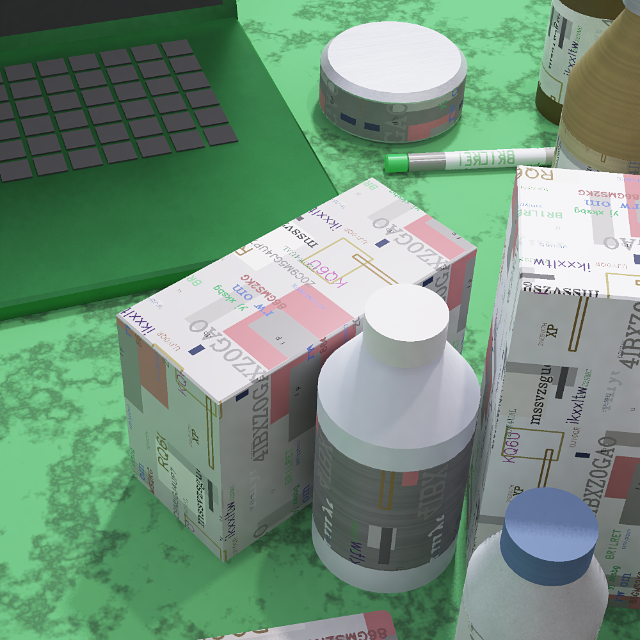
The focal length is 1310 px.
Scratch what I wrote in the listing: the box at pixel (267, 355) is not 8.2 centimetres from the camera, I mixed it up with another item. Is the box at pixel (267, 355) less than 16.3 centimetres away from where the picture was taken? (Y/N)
N

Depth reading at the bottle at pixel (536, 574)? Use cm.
Roughly 41.4 centimetres

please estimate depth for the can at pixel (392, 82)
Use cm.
Roughly 73.2 centimetres

